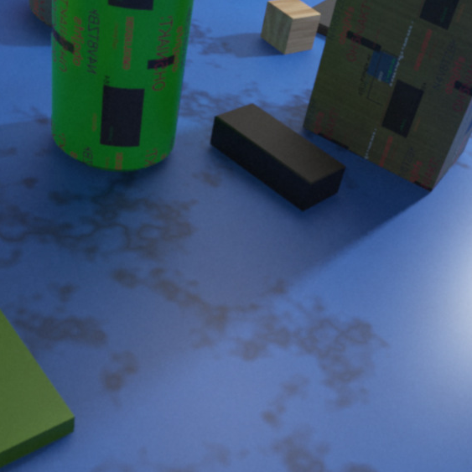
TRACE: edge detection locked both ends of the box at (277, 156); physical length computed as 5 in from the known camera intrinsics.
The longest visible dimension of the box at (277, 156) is 5 in.
